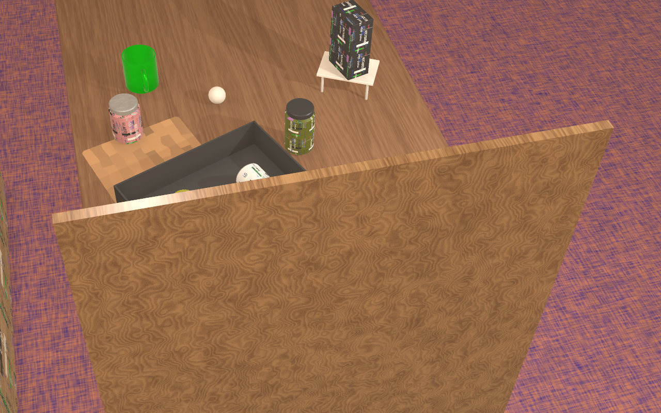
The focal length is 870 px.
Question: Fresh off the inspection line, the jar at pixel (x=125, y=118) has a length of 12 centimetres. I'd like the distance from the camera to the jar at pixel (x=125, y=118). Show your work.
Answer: Actual span = 12.0 cm (from the question)
Edges: (121, 93), (130, 143)
Span in the image = √((130 − 121)² + (143 − 93)²) = 51 px
Depth = focal length × actual span ÷ span in the image = 870 × 12.0 ÷ 51 = 204.7 cm
